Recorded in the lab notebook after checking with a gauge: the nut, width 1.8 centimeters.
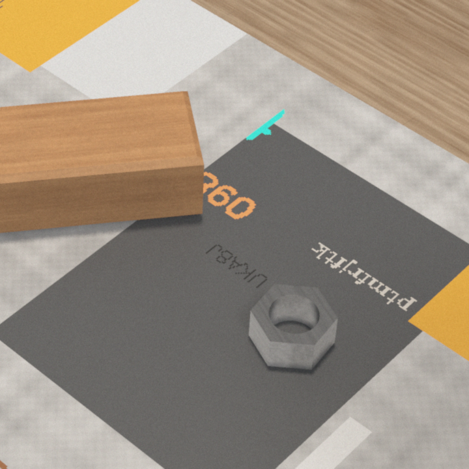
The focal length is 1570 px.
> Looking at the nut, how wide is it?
1.8 centimeters
